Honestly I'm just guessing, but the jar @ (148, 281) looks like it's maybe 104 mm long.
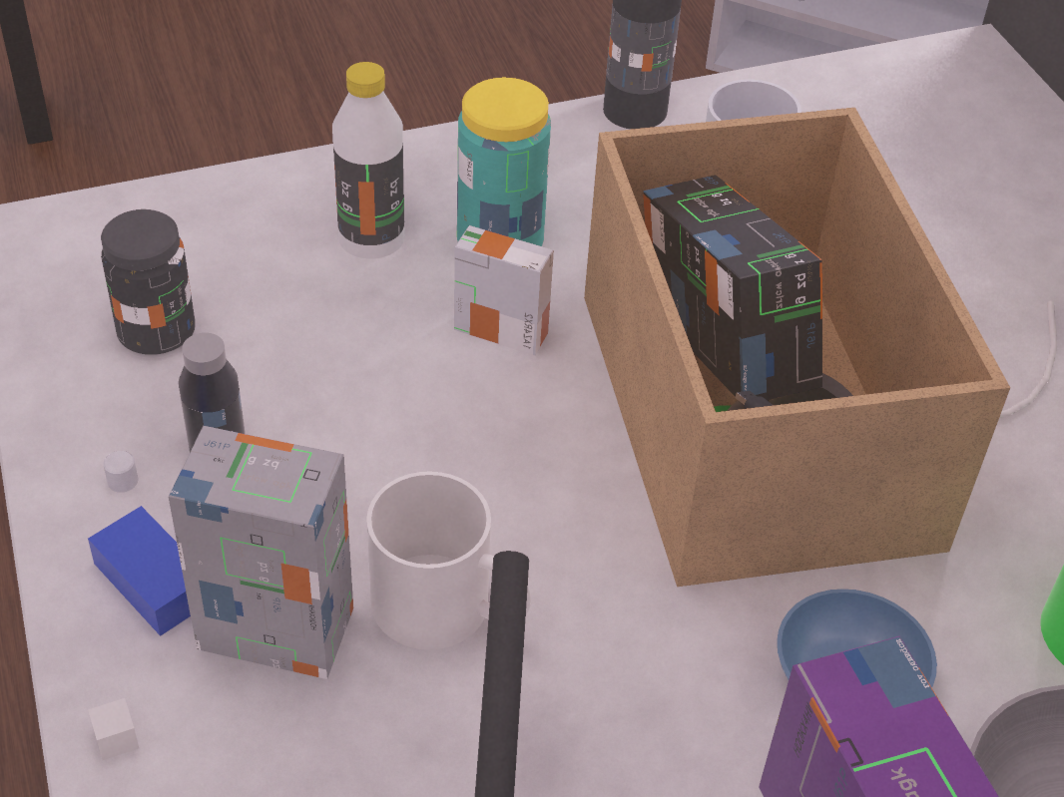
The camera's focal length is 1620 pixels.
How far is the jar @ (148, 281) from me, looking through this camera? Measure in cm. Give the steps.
Real size ≈ 11.5 cm
Opposite edges: (134, 209), (162, 352)
Size in pixels = √((162 - 134)² + (352 - 209)²) = 146 px
Depth = focal length · real size / size in pixels = 1620 · 11.5 / 146 = 127.6 cm
